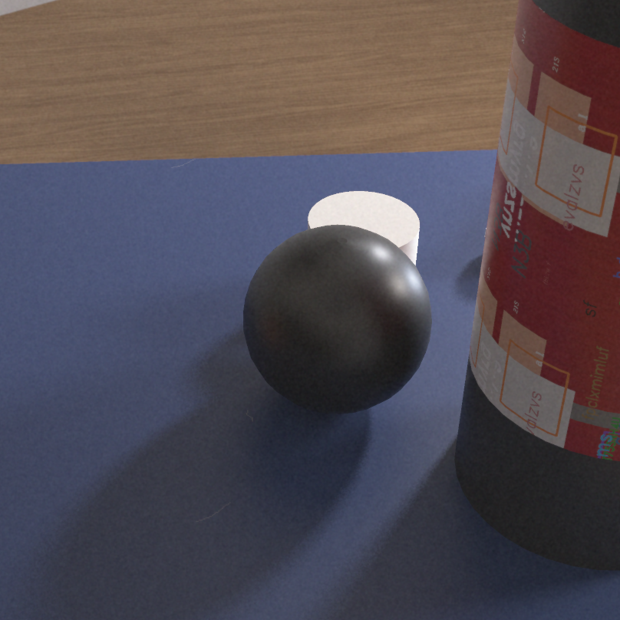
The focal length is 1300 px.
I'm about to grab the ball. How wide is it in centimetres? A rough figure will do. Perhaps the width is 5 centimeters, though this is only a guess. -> roughly 6 centimeters
